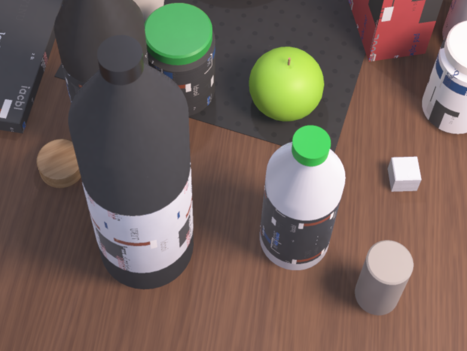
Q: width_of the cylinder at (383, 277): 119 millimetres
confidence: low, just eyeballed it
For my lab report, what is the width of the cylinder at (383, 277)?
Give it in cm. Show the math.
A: Depth ≈ 76.7 cm
Opposite edges: (361, 269), (405, 286)
Apparent size = sqrt((405 - 361)^2 + (286 - 269)^2) = 47 px
Focal length ≈ 910 px
Actual size = depth * apparent size / focal length = 76.7 * 47 / 910 = 4.0 cm
